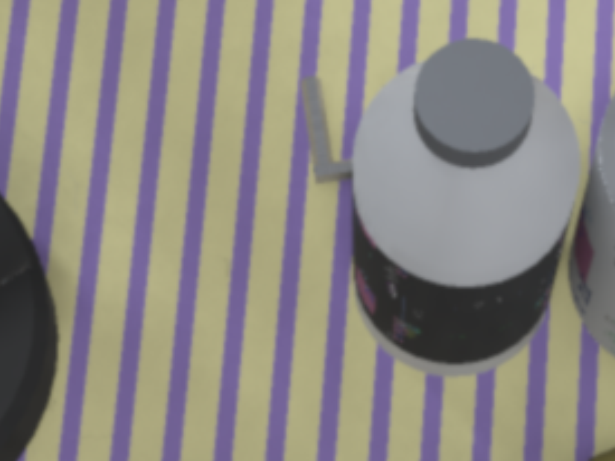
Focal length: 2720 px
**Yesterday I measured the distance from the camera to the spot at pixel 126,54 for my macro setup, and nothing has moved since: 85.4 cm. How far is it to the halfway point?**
42.7 cm.

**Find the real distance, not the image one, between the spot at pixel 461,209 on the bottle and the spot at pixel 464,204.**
Approximately 0.2 cm.

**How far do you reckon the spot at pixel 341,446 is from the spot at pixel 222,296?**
Approximately 5.9 cm.

